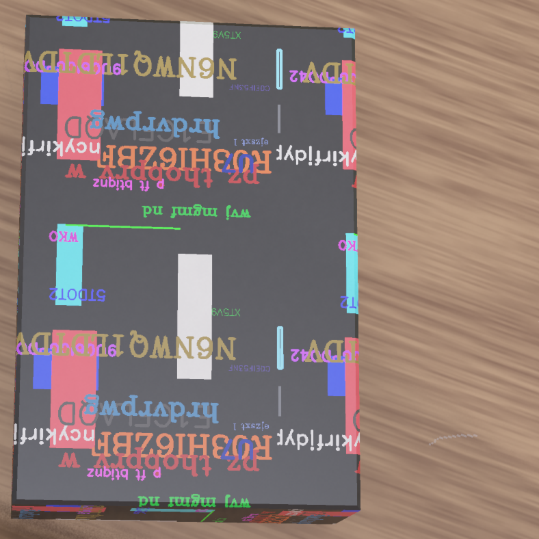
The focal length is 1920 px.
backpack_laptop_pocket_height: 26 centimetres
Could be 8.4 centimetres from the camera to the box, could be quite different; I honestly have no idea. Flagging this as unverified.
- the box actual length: 9.6 centimetres
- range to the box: 36.1 centimetres
